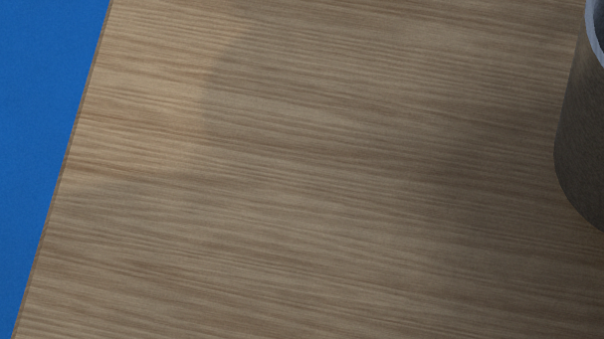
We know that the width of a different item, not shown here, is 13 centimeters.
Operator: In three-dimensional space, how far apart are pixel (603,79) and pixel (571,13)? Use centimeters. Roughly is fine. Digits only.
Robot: 13
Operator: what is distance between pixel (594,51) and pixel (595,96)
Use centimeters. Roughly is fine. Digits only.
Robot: 2
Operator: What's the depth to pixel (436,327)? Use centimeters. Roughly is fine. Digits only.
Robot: 88
